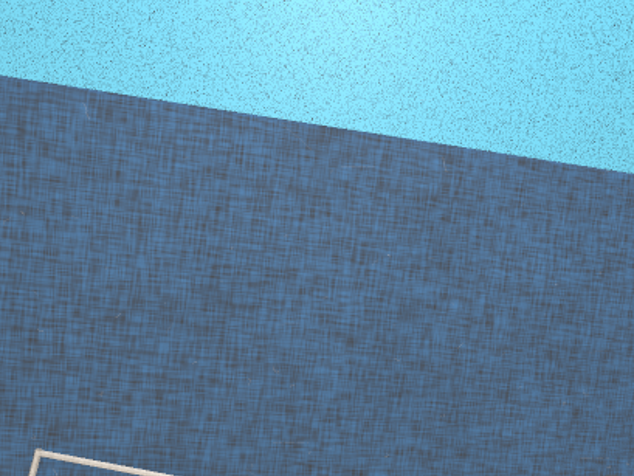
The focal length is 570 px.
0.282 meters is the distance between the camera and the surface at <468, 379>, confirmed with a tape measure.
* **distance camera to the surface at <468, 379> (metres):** 0.282
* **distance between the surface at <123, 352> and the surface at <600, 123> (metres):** 0.814
